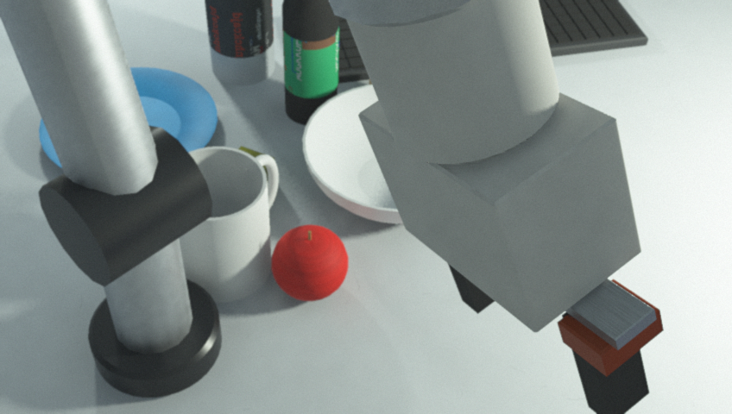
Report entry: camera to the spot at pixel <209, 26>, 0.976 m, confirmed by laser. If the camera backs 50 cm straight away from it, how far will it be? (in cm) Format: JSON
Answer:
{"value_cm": 147.6}
